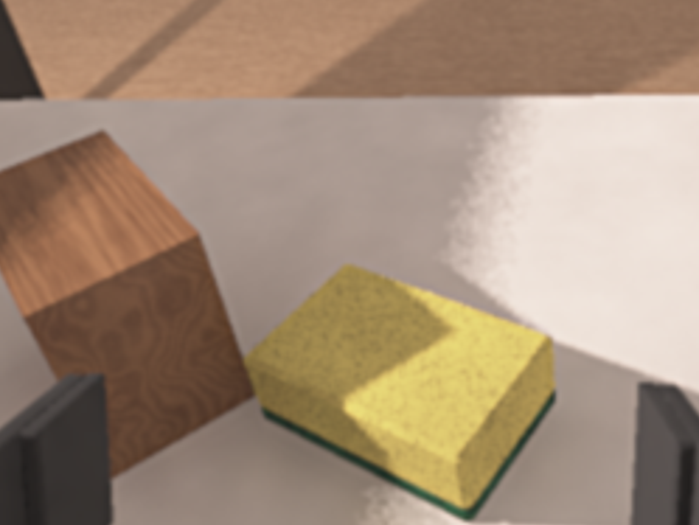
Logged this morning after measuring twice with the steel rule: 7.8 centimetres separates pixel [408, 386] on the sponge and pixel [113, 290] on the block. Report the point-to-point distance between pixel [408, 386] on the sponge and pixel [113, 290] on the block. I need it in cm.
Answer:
7.8 centimetres
